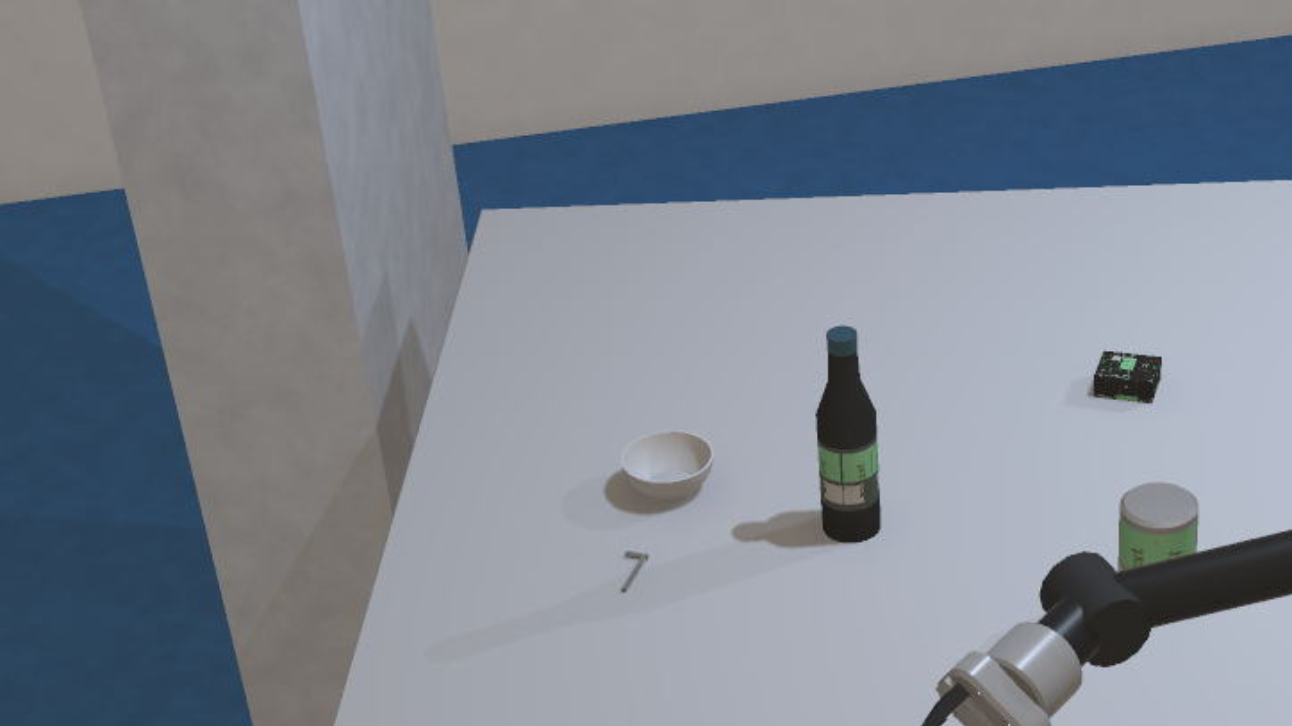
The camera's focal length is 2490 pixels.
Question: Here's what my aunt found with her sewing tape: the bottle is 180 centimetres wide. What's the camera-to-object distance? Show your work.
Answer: 180 centimetres can't be right, so I'll go by the picture.
Actual size ~ 5.7 cm
Endpoints: (818, 436), (875, 433)
Size in pixels = sqrt((875 - 818)**2 + (436 - 433)**2) = 57 px
Distance = focal length * actual size / size in pixels = 2490 * 5.7 / 57 = 249.0 cm
